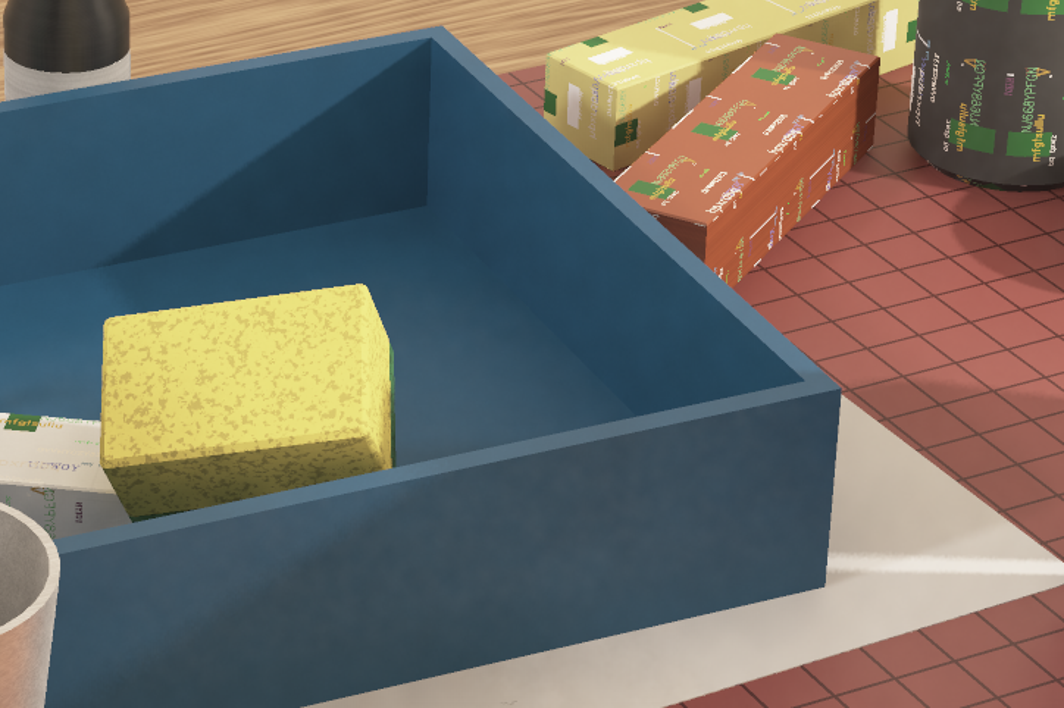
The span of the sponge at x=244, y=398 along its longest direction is 9 centimetres.
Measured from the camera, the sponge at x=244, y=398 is 124 centimetres away.
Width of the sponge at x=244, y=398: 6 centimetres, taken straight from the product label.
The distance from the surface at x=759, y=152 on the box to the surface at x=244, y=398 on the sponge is 32 centimetres.
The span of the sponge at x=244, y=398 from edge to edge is 6 centimetres.
